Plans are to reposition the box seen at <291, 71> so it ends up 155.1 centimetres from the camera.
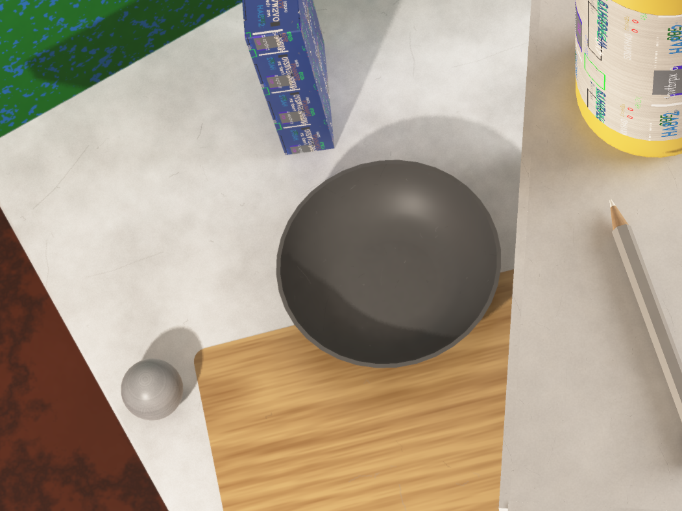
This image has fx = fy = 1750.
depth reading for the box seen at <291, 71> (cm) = 120.4
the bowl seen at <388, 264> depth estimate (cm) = 126.8
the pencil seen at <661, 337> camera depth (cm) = 66.7
